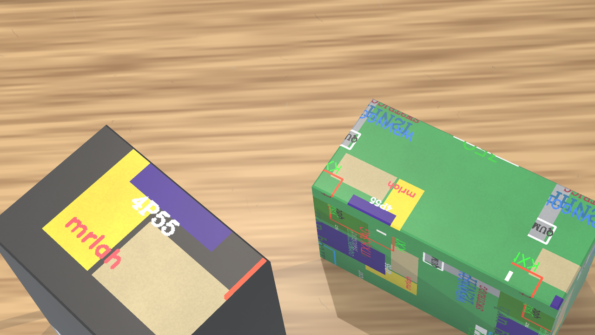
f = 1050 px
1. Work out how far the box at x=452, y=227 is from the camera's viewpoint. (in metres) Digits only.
0.473
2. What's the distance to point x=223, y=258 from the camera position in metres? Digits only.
0.376
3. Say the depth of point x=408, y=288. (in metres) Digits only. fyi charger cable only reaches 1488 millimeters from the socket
0.52
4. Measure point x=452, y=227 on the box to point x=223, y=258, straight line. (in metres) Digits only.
0.137
